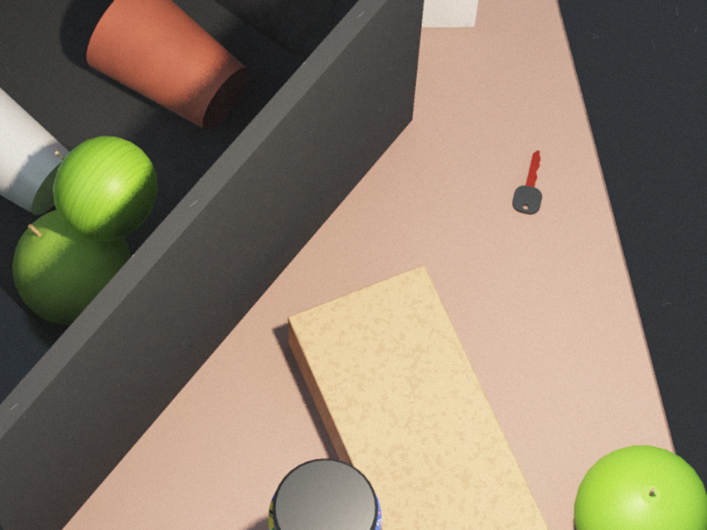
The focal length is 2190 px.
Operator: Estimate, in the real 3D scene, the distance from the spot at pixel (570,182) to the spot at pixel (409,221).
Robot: Estimated: 11 cm.
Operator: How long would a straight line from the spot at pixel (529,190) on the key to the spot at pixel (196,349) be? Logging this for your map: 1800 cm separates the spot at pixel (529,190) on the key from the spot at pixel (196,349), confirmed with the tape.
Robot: About 25 cm, going by the photo. Is 1800 cm a typo?
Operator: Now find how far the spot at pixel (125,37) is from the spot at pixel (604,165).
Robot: About 95 cm, straight-line.
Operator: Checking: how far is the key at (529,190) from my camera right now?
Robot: I'd say 146 cm.
